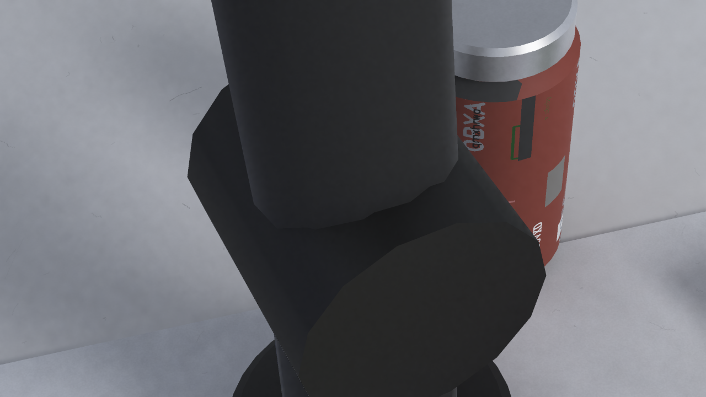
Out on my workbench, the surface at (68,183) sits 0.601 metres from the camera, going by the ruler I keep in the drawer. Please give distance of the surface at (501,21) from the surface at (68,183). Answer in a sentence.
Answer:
I get 0.222 metres.
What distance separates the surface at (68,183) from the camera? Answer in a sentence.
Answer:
The camera is 0.601 metres from the surface at (68,183).
